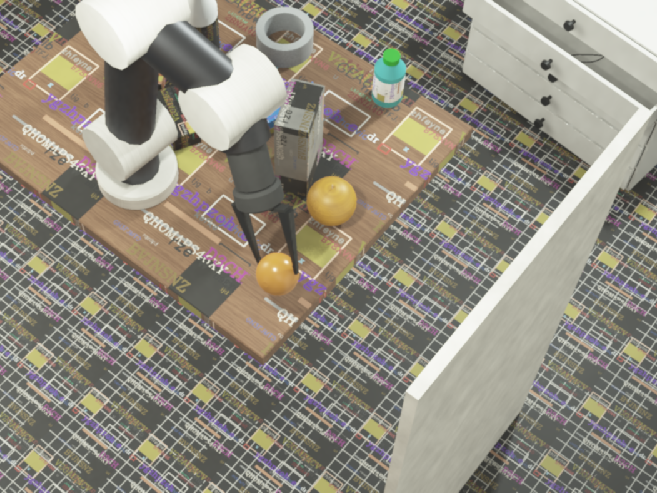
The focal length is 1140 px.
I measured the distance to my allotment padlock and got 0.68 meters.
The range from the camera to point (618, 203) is 3.07 meters.
